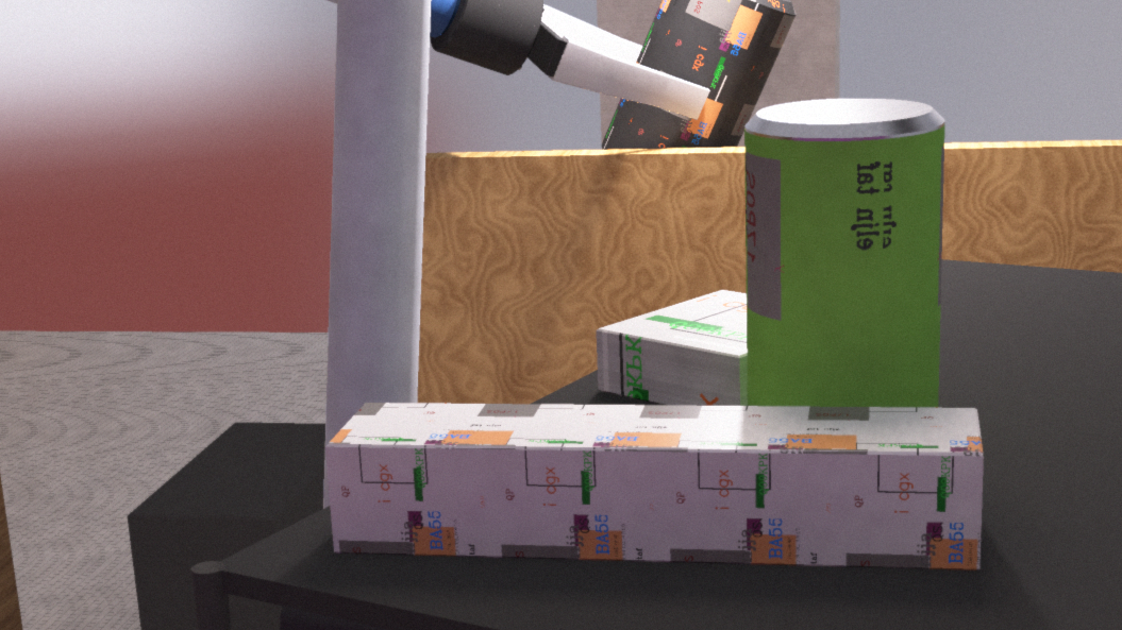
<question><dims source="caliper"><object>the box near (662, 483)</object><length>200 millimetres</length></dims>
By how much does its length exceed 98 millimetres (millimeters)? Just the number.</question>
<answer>102</answer>
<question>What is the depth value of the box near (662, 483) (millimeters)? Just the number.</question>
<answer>560</answer>
